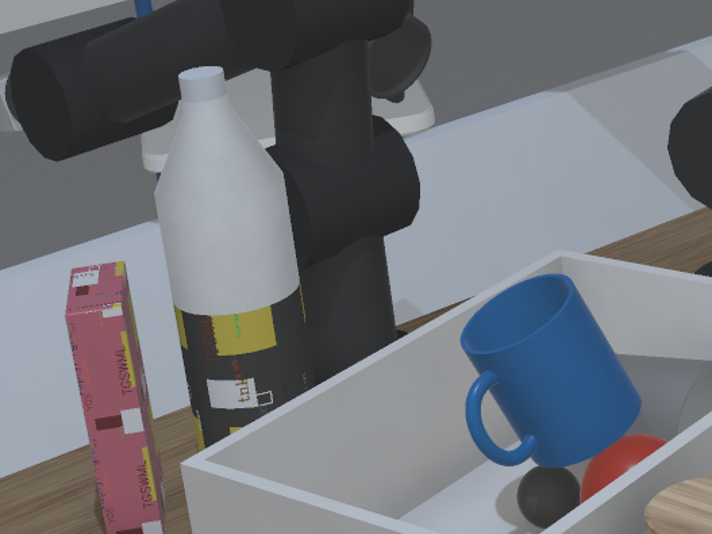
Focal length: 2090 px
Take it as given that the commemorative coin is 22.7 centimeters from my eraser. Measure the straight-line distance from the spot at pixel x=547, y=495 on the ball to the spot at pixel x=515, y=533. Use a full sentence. Measured point to point, the spot at pixel x=547, y=495 on the ball and the spot at pixel x=515, y=533 are 4.2 centimeters apart.
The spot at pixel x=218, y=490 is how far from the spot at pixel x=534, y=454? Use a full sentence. The straight-line distance between the spot at pixel x=534, y=454 and the spot at pixel x=218, y=490 is 21.2 centimeters.
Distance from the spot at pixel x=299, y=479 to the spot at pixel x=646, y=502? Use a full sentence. From the spot at pixel x=646, y=502 to the spot at pixel x=299, y=479 it is 25.4 centimeters.
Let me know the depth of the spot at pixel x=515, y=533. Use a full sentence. The spot at pixel x=515, y=533 is at a depth of 138.2 centimeters.
